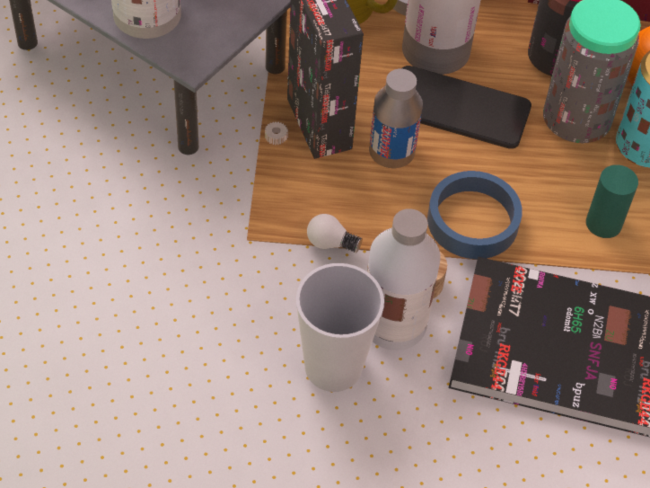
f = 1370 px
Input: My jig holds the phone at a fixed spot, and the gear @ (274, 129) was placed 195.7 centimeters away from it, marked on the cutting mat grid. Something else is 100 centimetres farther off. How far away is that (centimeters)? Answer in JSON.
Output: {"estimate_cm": 295.7}
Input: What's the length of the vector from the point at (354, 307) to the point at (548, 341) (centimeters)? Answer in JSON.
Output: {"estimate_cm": 26}
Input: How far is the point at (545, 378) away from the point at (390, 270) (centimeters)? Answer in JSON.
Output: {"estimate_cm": 25.6}
